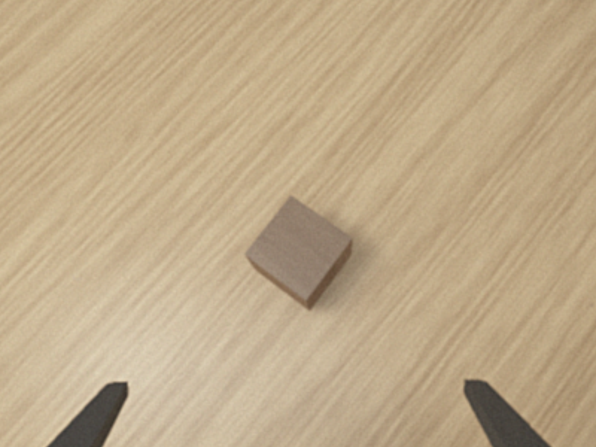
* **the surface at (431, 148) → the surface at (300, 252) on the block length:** 9.3 centimetres
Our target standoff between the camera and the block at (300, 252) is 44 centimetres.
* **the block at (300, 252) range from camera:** 23.5 centimetres
